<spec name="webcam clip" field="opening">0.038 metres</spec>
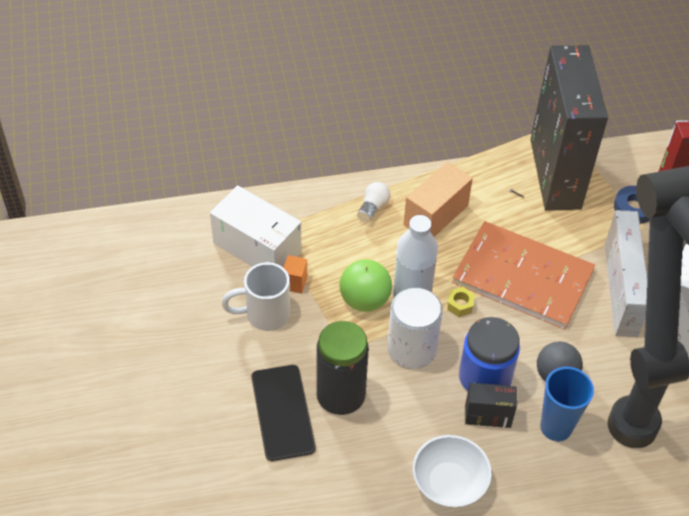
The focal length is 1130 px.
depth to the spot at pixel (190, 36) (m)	3.5
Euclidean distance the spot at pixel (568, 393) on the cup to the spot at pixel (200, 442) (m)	0.5
